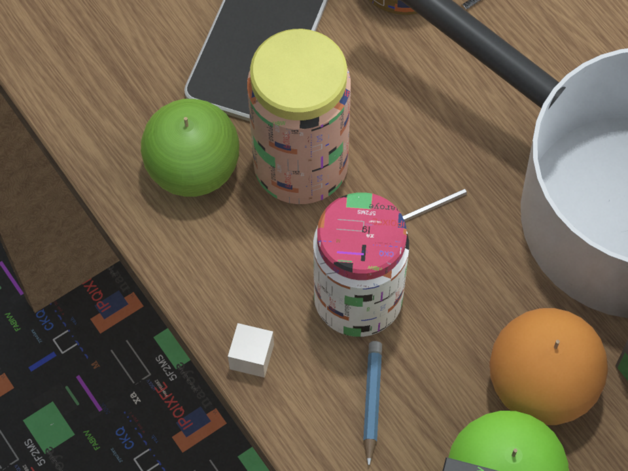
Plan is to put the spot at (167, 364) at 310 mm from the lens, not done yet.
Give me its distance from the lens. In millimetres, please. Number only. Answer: 2033
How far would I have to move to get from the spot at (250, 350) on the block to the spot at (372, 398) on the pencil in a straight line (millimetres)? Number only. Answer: 90
